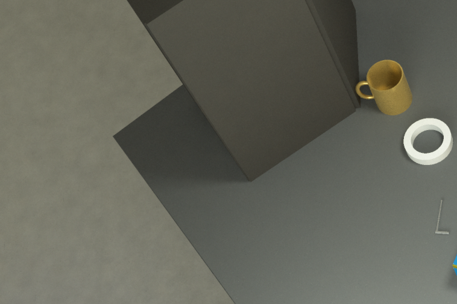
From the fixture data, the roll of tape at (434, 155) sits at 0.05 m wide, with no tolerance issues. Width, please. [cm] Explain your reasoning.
True size ≈ 5.0 cm, as given
There's nothing to calculate: the width is 5.0 cm.
